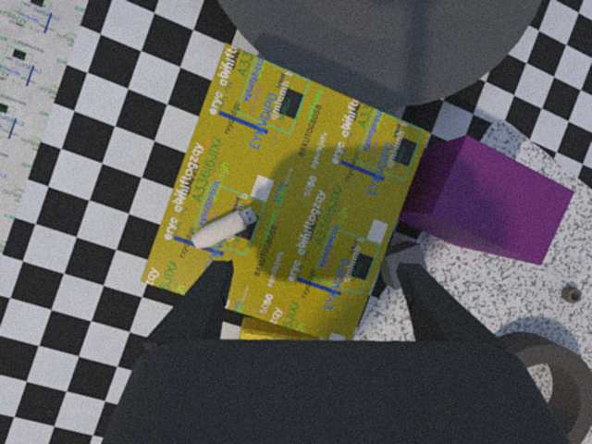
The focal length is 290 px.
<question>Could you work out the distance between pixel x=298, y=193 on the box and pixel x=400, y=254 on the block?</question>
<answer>About 10.4 centimeters.</answer>
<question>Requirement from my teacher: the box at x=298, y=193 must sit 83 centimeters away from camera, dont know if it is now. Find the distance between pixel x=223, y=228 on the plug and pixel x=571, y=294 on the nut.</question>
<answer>Looks like 30.4 centimeters.</answer>
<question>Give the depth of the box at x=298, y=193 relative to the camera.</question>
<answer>Somewhere near 16.4 centimeters.</answer>
